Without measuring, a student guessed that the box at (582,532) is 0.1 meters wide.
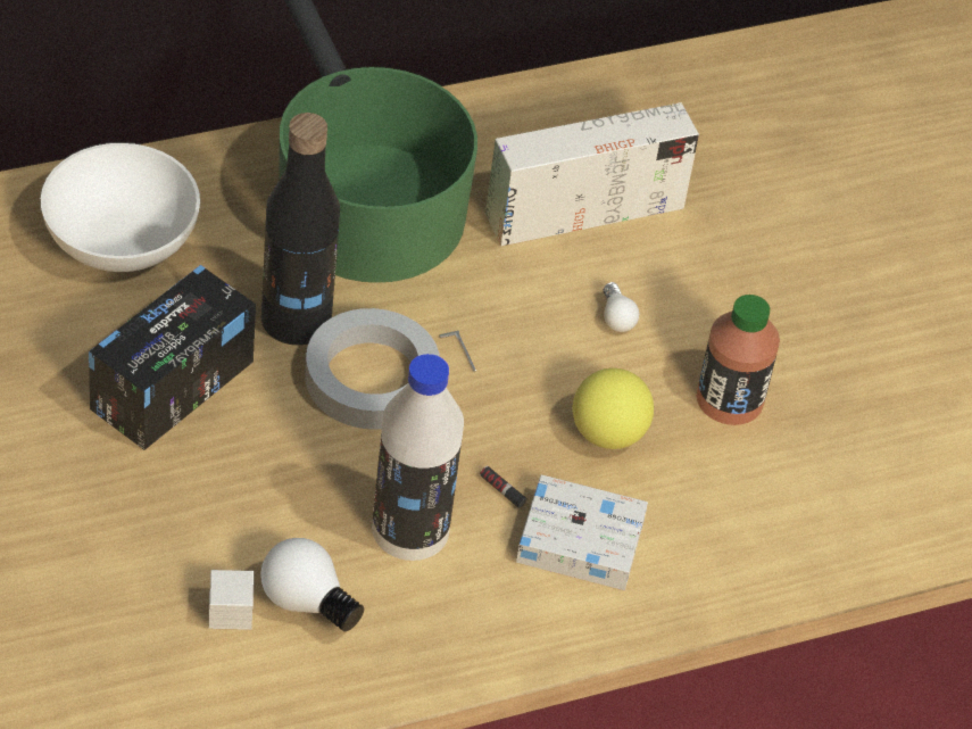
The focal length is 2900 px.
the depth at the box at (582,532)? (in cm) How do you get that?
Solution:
True span ≈ 8.8 cm
Opposite edges: (528, 518), (636, 546)
Span in pixels = √((636 - 528)² + (546 - 518)²) = 112 px
Depth = focal length · true span / span in pixels = 2900 · 8.8 / 112 = 227.9 cm
